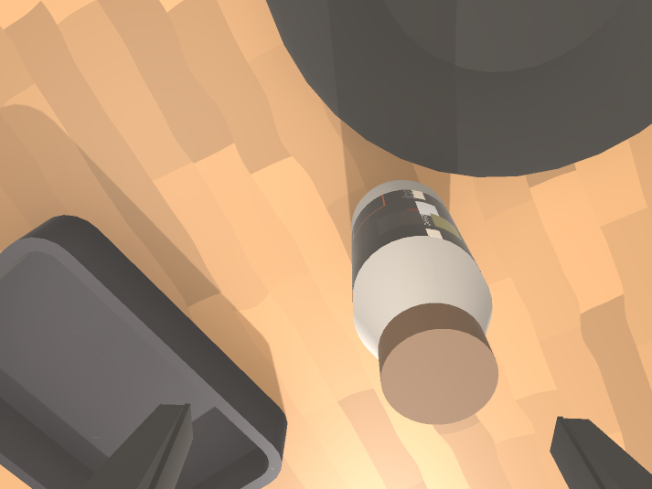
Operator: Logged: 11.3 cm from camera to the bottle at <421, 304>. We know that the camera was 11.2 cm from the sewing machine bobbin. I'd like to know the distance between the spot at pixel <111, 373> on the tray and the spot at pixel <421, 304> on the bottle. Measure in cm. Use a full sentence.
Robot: Going straight from the spot at pixel <111, 373> on the tray to the spot at pixel <421, 304> on the bottle covers 15.5 cm.
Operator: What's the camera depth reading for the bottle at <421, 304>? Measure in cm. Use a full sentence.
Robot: The bottle at <421, 304> sits 11.3 cm from the camera.
